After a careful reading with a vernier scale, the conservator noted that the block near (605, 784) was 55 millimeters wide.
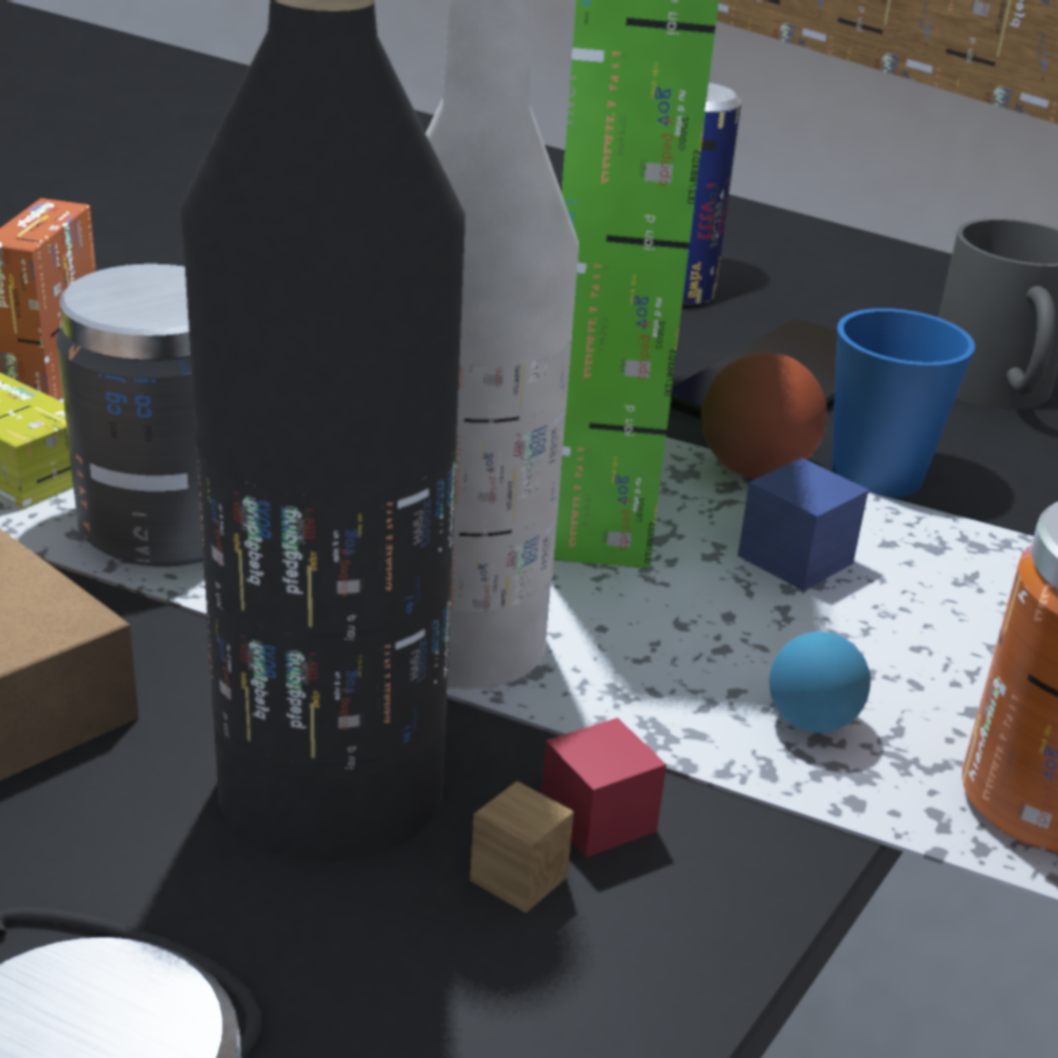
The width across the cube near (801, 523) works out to 78 millimeters.
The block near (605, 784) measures 55 millimeters across.
